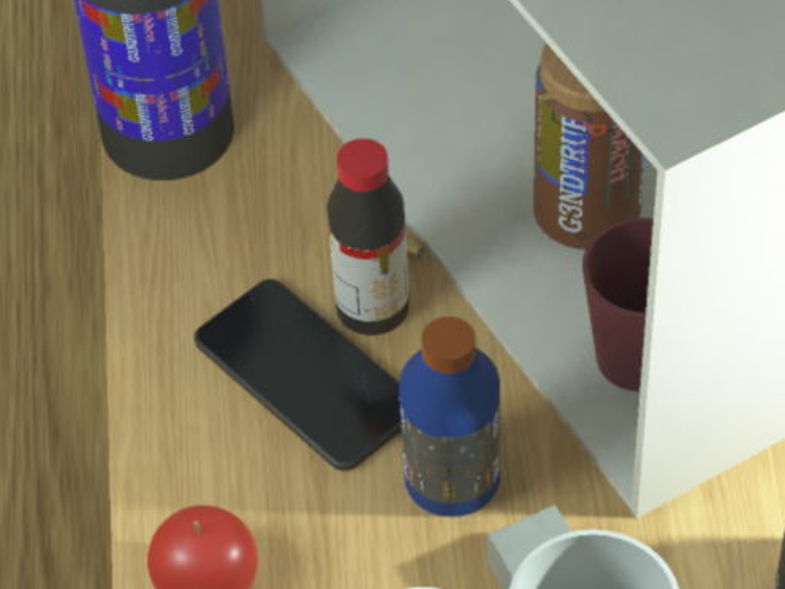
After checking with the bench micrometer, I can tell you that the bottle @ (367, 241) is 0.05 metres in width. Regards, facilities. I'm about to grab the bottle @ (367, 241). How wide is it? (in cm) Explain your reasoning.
True size = 5.0 cm, as given
There's nothing to calculate: the width is 5.0 cm.
